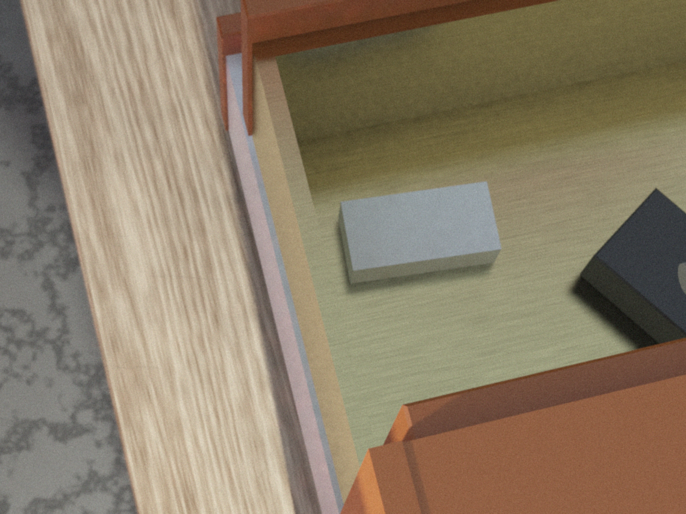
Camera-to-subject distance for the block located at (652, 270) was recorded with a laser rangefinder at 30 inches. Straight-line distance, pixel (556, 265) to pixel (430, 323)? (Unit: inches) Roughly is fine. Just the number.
3
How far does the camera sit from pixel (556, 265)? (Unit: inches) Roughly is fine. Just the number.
31
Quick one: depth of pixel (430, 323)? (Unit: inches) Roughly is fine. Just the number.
31
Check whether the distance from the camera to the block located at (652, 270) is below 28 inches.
no
